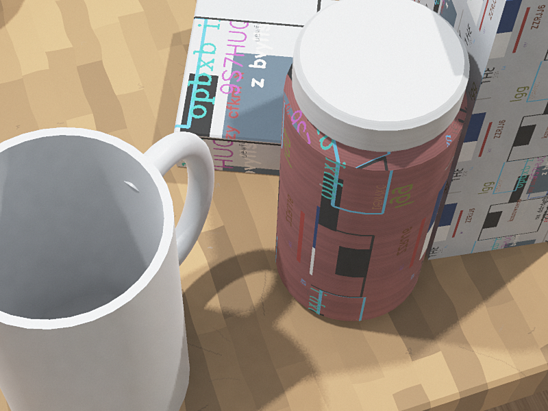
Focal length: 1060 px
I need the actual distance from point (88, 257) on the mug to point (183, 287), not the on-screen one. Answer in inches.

1.9 inches.

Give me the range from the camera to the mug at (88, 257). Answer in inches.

16 inches.

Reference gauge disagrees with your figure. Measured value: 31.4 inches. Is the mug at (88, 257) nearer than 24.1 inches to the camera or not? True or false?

False.

